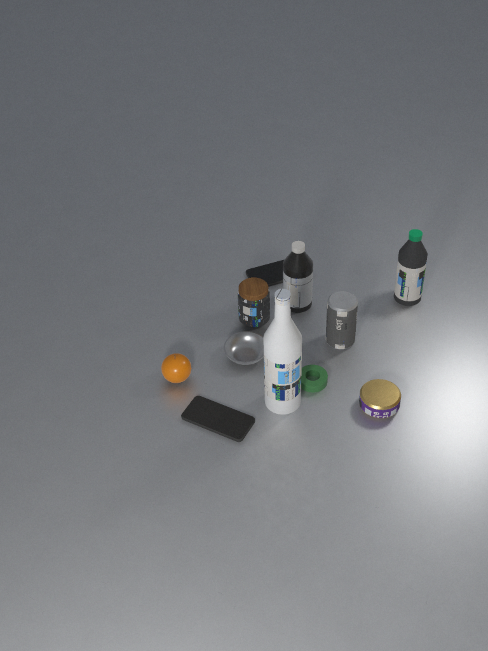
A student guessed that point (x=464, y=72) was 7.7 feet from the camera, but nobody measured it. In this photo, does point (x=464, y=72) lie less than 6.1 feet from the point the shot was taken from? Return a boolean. false
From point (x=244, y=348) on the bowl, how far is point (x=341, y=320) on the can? As the crow flies, point (x=244, y=348) on the bowl to point (x=341, y=320) on the can is 0.8 feet.
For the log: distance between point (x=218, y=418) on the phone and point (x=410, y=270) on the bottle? The vector from point (x=218, y=418) on the phone to point (x=410, y=270) on the bottle has a length of 1.8 feet.
